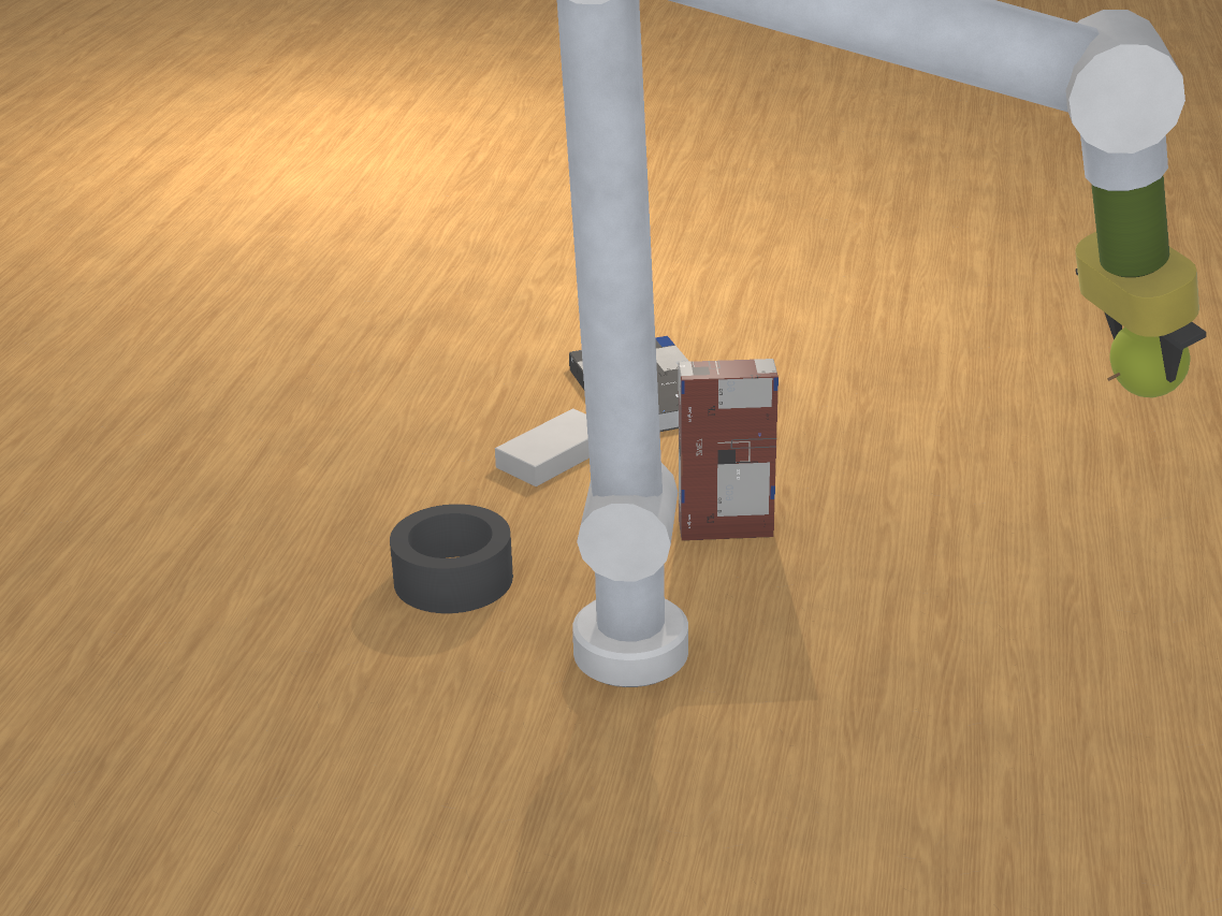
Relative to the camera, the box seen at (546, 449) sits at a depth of 1.79 m.
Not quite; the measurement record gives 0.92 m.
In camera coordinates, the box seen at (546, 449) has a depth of 0.92 m.
